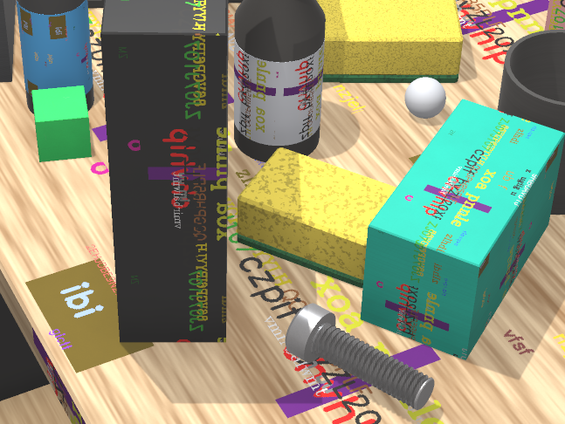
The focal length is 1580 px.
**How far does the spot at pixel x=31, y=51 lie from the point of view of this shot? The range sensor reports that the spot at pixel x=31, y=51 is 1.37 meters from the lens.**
1.37 meters.

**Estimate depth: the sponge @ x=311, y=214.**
1.25 meters.

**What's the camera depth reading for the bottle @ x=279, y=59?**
1.3 meters.

